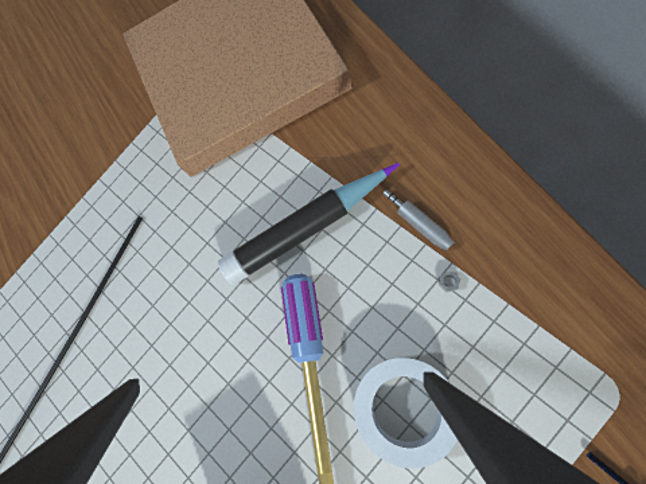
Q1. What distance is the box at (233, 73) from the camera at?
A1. 28.1 centimetres

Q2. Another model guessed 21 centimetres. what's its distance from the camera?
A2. 28.1 centimetres

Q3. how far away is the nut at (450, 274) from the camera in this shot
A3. 24.5 centimetres

